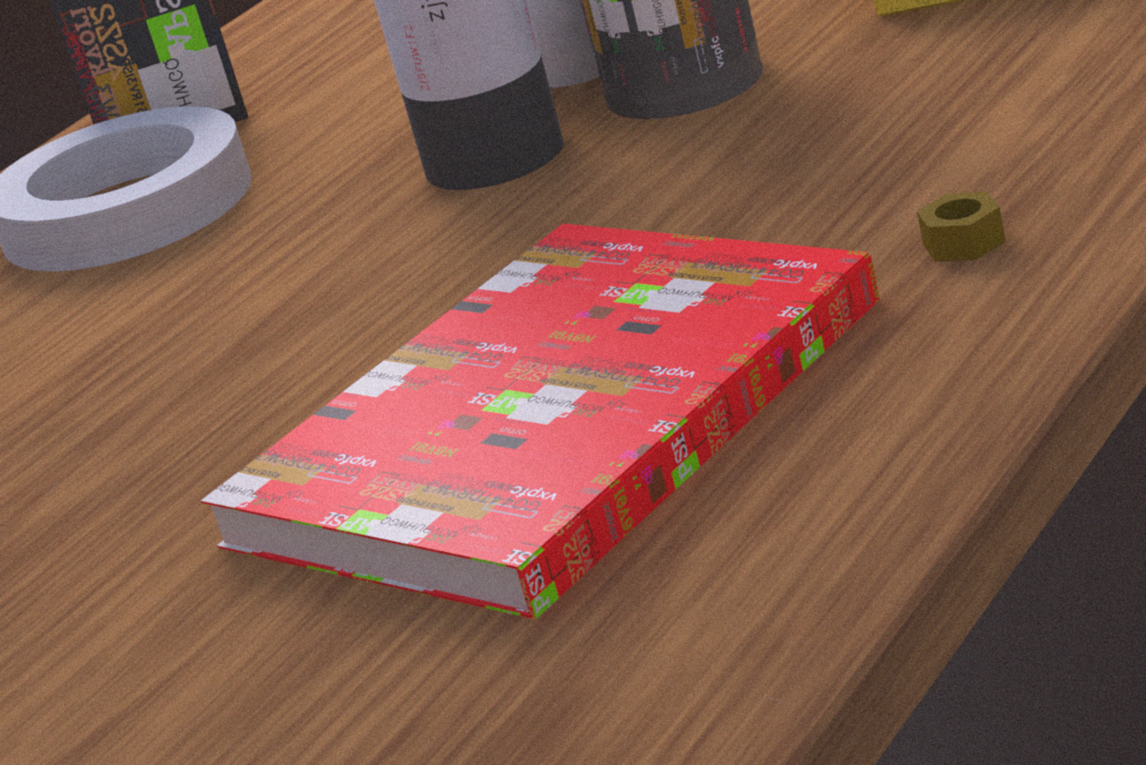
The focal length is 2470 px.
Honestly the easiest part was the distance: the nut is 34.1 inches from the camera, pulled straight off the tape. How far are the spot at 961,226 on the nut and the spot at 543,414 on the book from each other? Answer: 6.7 inches.
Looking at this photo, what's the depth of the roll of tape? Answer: 41.6 inches.
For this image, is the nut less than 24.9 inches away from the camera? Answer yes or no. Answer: No.
